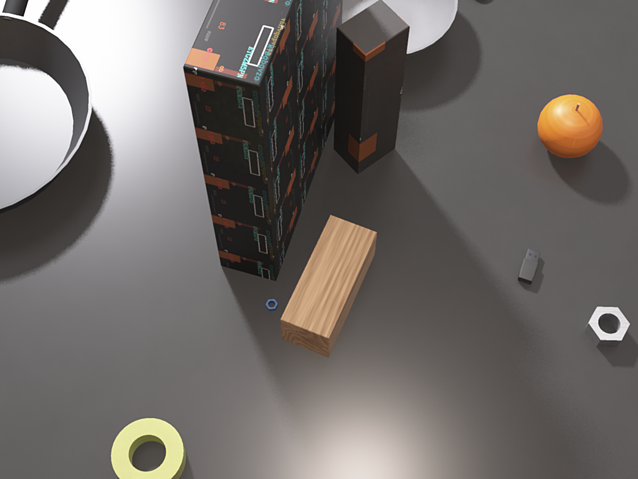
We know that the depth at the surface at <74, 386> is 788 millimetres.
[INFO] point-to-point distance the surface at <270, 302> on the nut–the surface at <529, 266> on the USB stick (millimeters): 207
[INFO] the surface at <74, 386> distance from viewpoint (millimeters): 788
